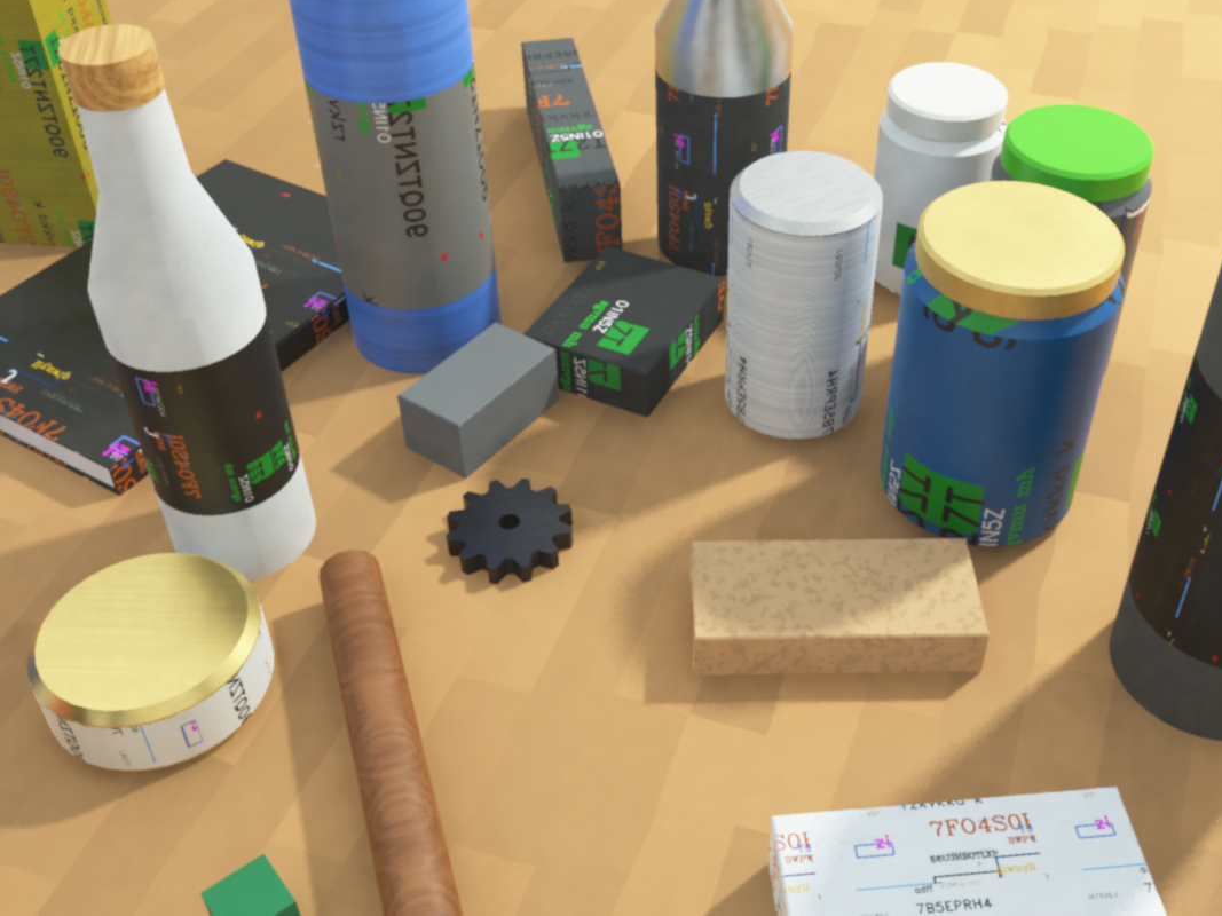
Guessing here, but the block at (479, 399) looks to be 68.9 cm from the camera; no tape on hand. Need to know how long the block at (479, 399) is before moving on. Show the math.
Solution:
Depth ≈ 65.5 cm
Opposite edges: (415, 451), (543, 343)
Span in the image = sqrt((543 - 415)^2 + (451 - 343)^2) = 167 px
Focal length ≈ 1400 px
Physical span = depth * span in the image / focal length = 65.5 * 167 / 1400 = 7.8 cm
